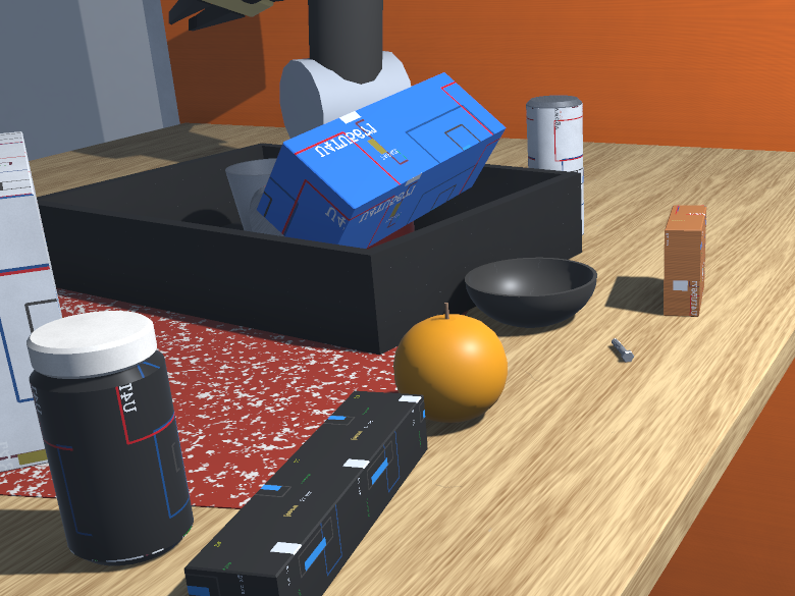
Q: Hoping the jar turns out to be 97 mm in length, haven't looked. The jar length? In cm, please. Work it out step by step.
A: Distance from the camera ≈ 53.4 cm
Edges: (85, 312), (135, 562)
Apparent size = √((135 − 85)² + (562 − 312)²) = 255 px
Focal length ≈ 1100 px
Real size = distance from the camera × apparent size ÷ focal length = 53.4 × 255 ÷ 1100 = 12.4 cm
